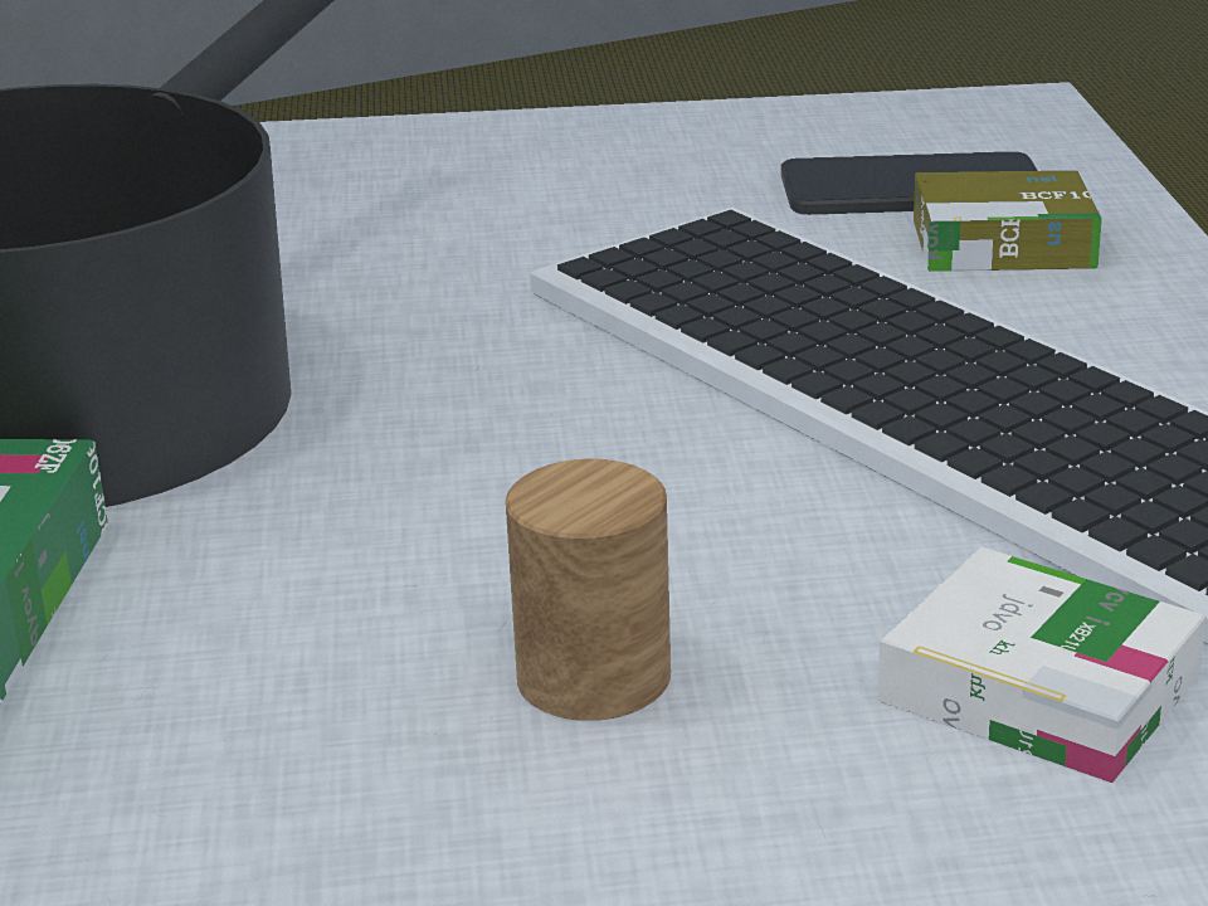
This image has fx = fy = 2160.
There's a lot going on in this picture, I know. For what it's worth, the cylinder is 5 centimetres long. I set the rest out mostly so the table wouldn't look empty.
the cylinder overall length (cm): 5
